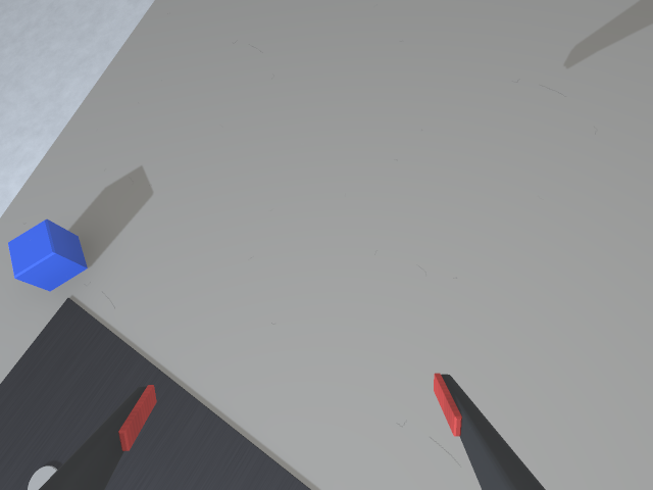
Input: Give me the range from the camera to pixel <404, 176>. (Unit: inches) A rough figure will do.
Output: 12 inches
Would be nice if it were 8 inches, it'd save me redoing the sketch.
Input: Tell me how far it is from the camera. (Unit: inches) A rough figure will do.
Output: 12 inches
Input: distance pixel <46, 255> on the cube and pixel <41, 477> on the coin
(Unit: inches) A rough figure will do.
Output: 6 inches
